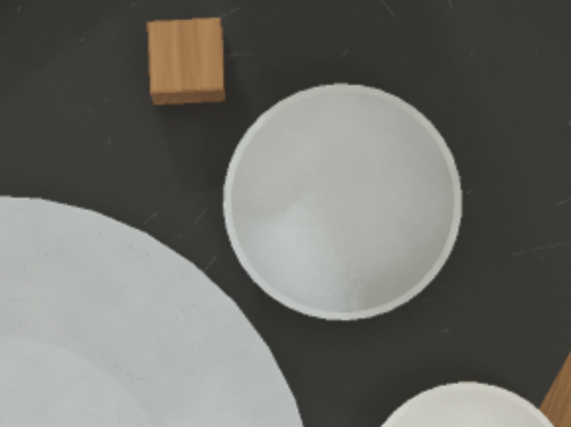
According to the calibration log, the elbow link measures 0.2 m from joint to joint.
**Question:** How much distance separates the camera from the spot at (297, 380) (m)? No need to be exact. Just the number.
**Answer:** 1.5

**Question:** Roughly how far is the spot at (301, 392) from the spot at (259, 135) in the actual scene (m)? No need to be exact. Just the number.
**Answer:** 0.1

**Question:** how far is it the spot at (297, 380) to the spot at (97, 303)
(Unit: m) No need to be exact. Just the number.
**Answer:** 0.1

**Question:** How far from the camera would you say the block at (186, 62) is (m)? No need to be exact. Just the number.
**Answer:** 1.5

